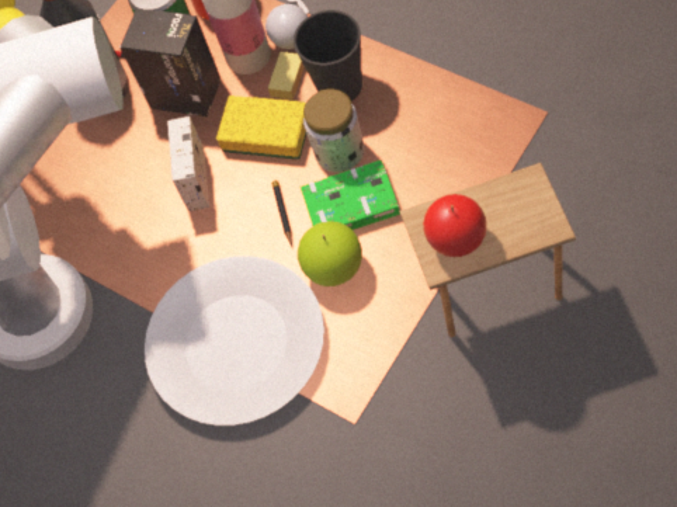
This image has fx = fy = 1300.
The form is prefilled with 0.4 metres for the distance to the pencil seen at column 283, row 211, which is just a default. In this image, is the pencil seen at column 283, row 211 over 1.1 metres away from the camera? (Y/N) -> Y
